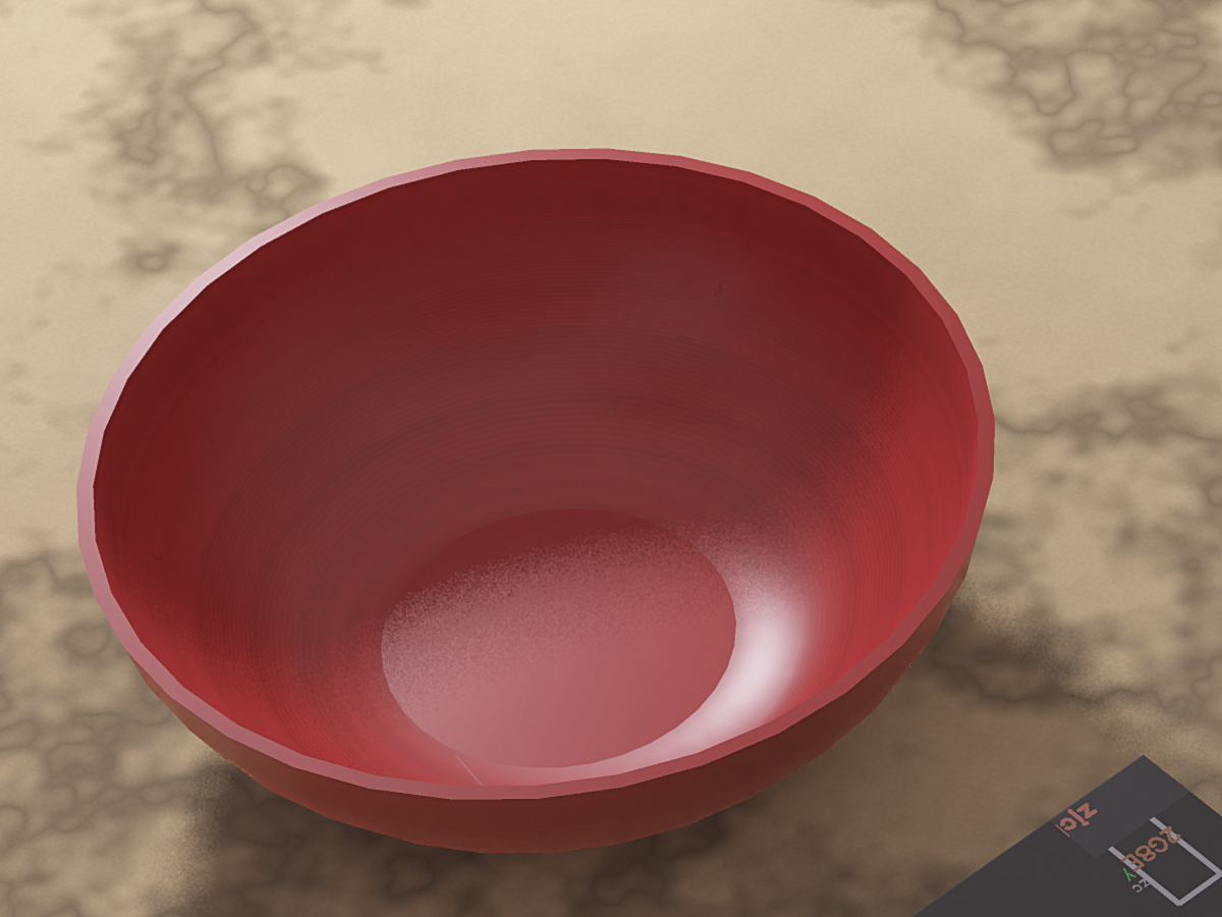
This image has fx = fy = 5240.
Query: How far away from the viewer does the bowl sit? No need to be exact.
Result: ~99 cm
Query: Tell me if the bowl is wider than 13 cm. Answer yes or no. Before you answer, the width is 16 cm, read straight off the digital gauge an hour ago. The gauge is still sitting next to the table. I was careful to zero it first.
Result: yes
